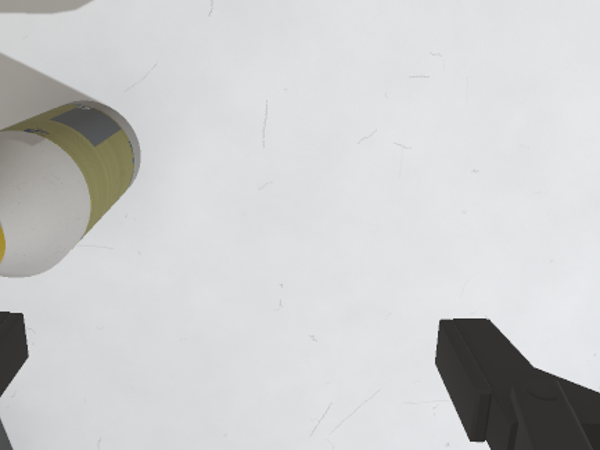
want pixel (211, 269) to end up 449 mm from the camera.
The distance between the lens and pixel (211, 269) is 366 mm.
